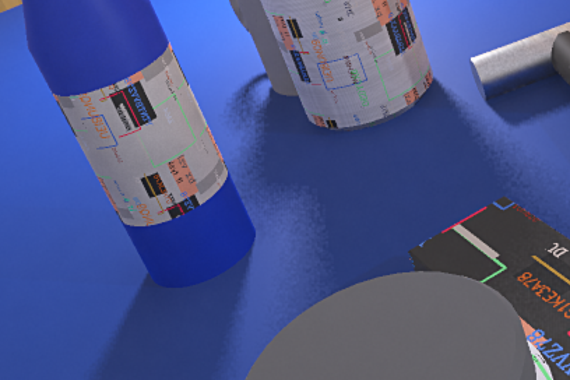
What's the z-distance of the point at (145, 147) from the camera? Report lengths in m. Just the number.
0.464
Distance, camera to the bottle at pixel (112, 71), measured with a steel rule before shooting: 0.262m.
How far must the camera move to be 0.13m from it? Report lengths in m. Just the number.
0.132
